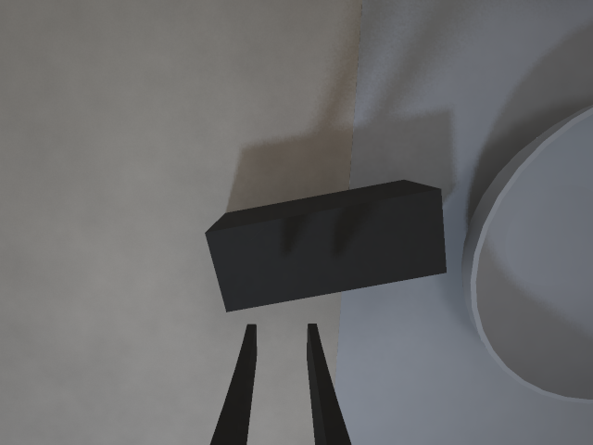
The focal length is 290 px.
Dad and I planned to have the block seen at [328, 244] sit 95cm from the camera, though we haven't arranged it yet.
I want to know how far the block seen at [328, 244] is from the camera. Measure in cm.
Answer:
15.6
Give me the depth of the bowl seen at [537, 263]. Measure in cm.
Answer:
21.2
